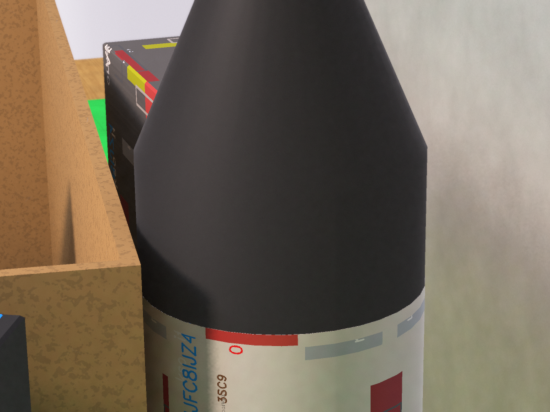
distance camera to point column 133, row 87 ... 549 millimetres
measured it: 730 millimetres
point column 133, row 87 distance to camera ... 730 millimetres
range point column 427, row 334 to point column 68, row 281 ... 982 millimetres
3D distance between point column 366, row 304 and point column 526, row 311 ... 747 millimetres
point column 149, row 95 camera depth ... 703 millimetres
